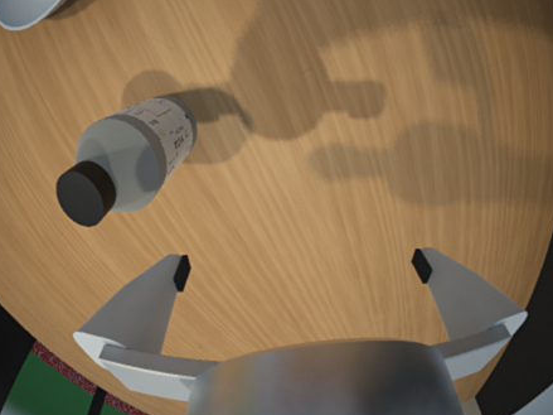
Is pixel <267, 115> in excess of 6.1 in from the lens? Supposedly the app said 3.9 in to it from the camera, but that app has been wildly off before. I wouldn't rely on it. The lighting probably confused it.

Yes.

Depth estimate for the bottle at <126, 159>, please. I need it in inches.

4.8 in.

